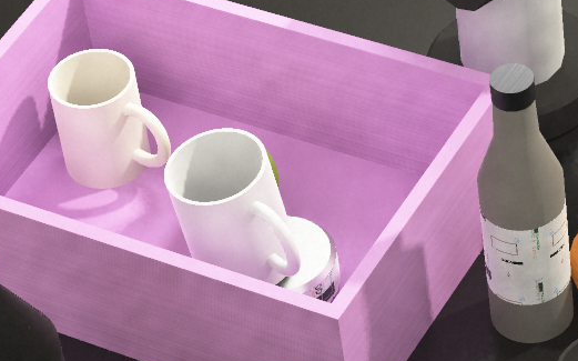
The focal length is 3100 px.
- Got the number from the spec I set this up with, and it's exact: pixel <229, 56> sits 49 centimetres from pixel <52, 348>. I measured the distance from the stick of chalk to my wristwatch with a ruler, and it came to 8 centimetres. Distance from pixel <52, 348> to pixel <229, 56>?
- 49 centimetres.
